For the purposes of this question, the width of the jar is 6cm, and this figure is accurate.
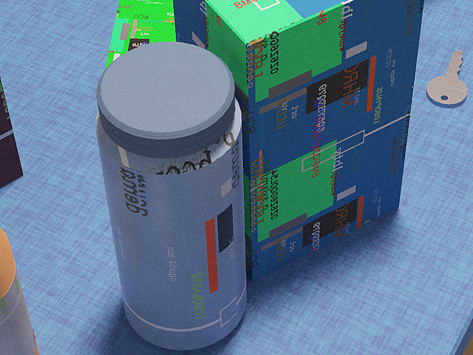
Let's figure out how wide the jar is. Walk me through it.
Actual span = 6.0 cm (from the question)
No estimate is needed, so the answer is 6.0 cm.
